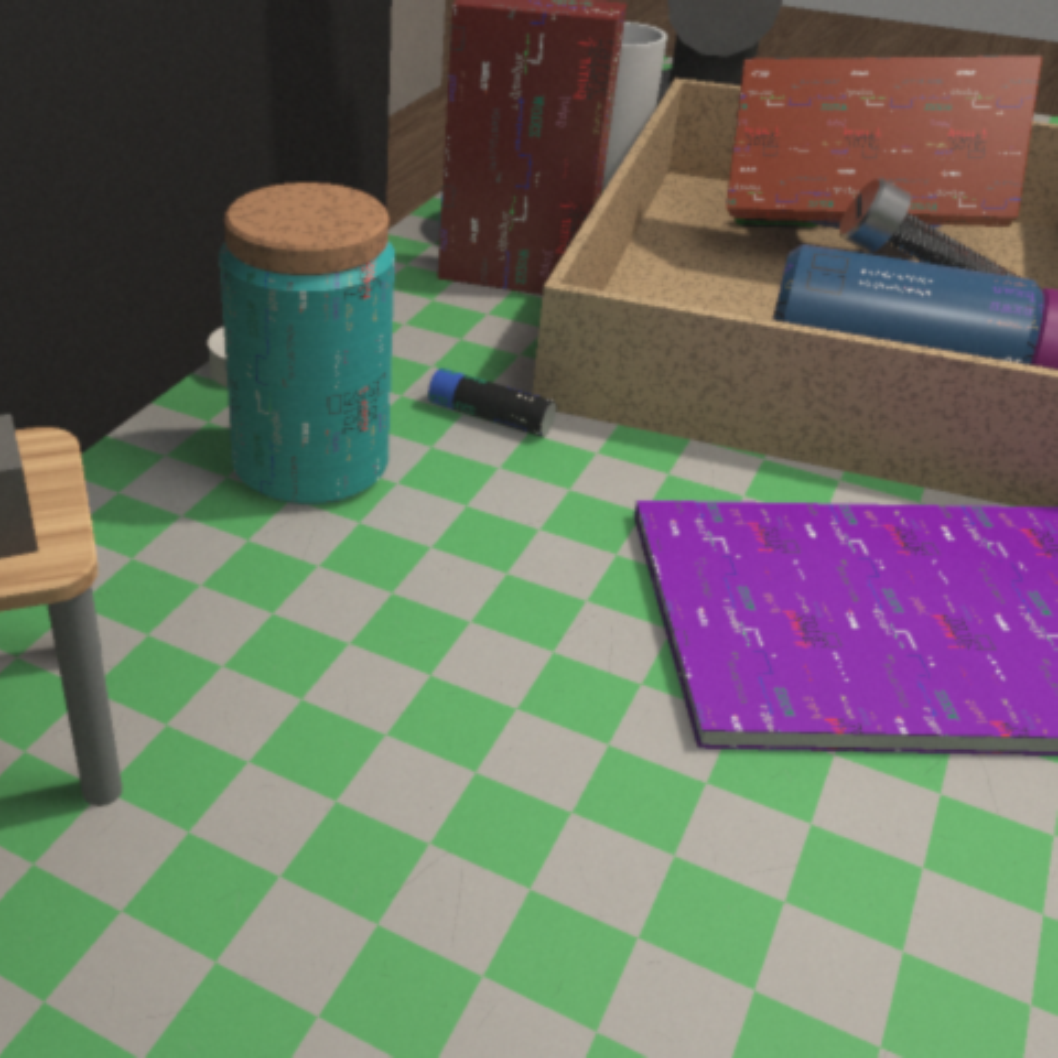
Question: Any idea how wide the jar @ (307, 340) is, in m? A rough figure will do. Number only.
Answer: 0.08

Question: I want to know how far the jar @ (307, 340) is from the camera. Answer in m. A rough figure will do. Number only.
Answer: 0.56

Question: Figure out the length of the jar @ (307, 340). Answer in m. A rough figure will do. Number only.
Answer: 0.15

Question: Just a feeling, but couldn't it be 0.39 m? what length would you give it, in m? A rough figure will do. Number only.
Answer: 0.15

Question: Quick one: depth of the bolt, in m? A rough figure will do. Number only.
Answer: 0.68

